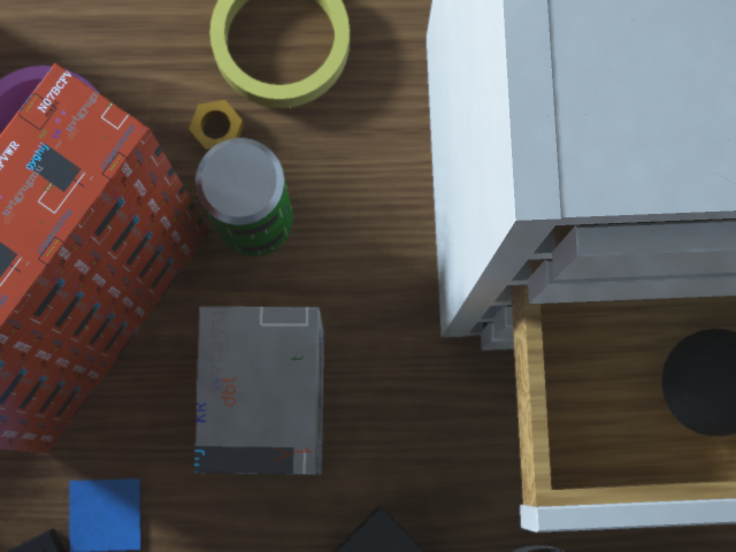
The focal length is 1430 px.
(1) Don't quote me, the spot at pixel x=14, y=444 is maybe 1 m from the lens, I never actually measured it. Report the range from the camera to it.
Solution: ~0.858 m.
